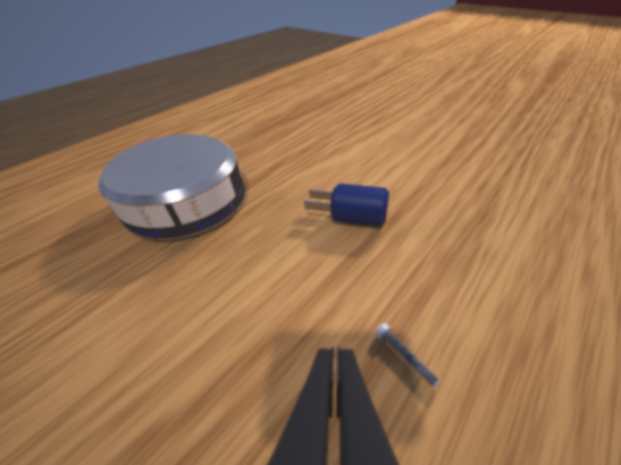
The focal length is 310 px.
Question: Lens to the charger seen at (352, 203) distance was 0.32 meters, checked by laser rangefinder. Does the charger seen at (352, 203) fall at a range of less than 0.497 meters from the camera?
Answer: yes

